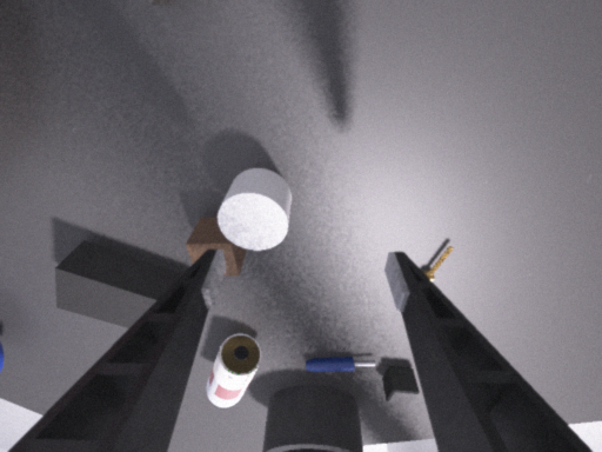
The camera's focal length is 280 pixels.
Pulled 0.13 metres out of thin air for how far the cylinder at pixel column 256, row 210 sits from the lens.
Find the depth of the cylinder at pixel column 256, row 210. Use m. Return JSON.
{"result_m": 0.12}
